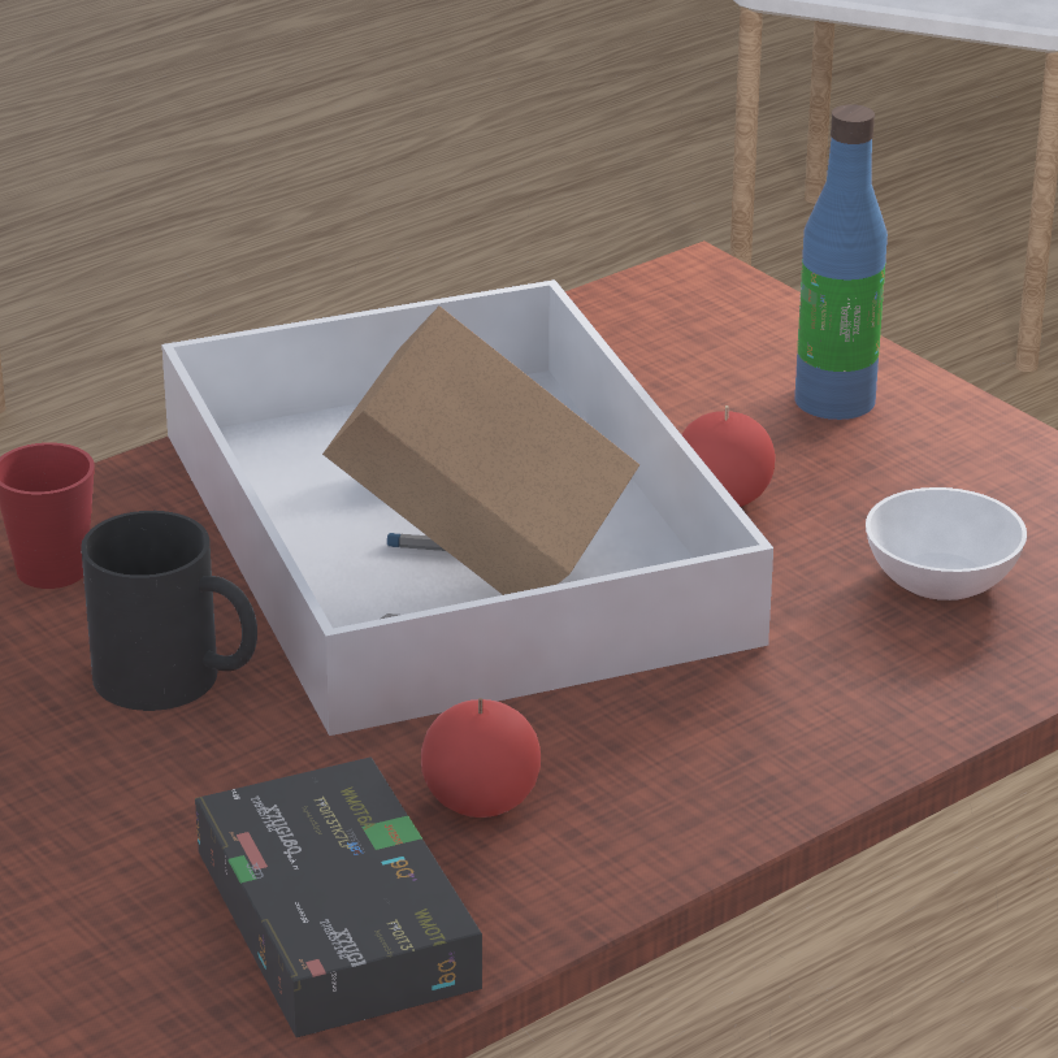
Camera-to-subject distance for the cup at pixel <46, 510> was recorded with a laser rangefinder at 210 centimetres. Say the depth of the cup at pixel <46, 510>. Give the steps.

Depth: about 210.0 cm (your figure)
There's nothing to calculate: the depth is 210.0 cm.
